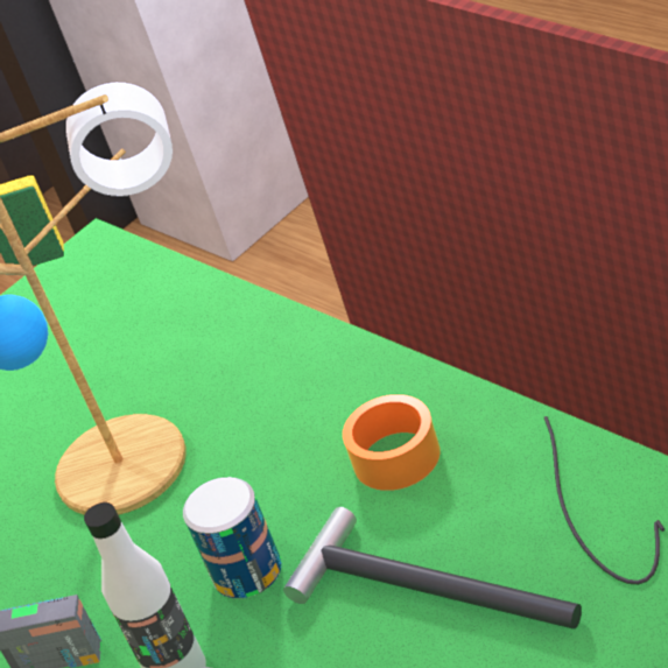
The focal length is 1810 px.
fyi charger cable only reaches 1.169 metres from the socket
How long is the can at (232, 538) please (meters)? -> 0.13
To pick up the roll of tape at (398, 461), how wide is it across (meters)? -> 0.09
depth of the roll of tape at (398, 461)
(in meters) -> 1.9
